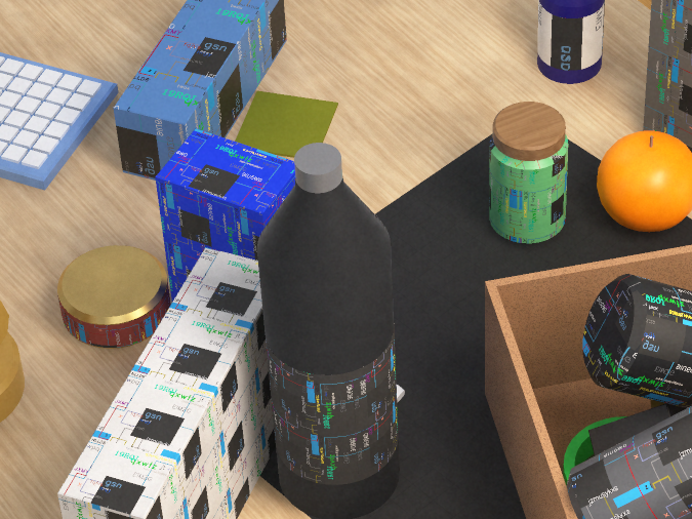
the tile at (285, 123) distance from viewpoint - 198 centimetres.
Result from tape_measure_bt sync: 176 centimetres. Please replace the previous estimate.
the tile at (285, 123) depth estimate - 176 centimetres.
